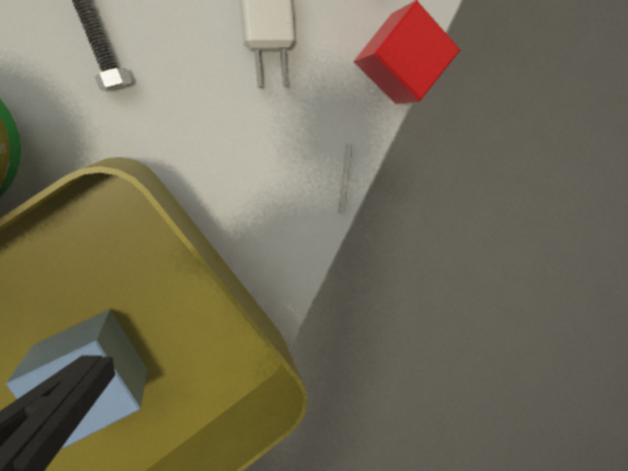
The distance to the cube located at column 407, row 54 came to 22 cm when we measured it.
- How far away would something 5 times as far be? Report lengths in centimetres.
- It works out to 110 cm.
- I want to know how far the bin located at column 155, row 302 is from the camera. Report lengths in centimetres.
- It's 24.7 cm away.
